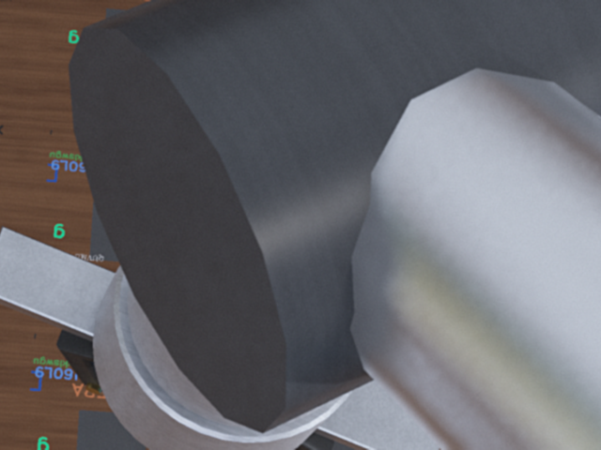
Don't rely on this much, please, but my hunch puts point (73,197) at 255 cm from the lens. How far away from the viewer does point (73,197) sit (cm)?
225.8 cm
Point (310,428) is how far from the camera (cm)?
65.7 cm
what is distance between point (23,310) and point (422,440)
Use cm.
11.4 cm
